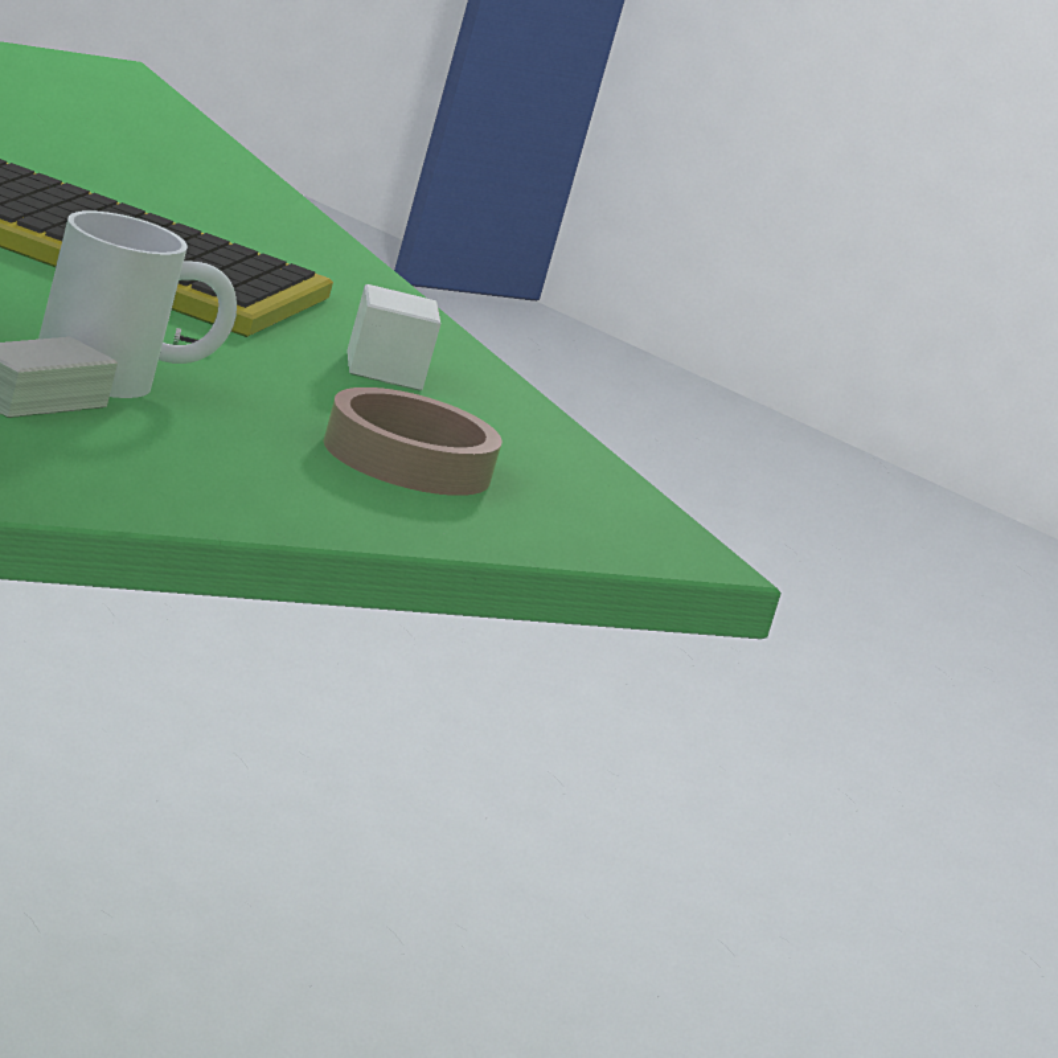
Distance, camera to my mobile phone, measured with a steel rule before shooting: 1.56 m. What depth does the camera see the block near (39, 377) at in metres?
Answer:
2.17
